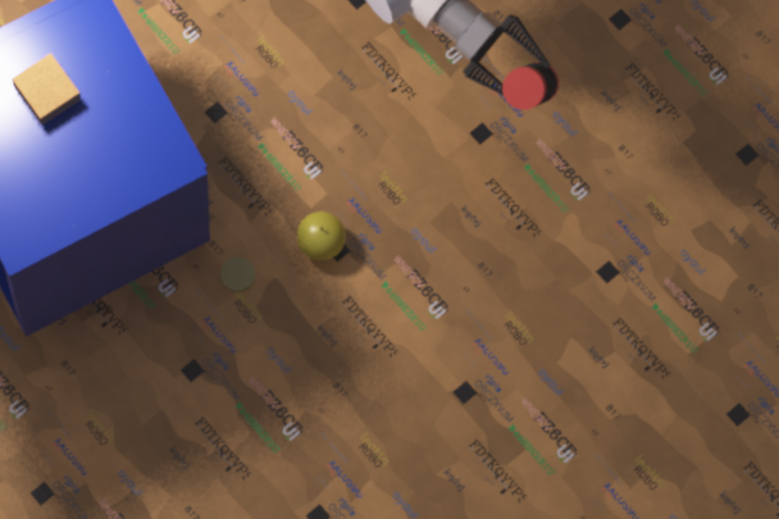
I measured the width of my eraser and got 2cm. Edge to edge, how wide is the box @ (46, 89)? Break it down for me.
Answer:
Distance ≈ 377.3 cm
Edge pixels: (26, 103), (65, 75)
Size in pixels = √((65 − 26)² + (103 − 75)²) = 48 px
Focal length ≈ 3110 px
True size = distance × size in pixels / focal length = 377.3 × 48 / 3110 = 5.8 cm
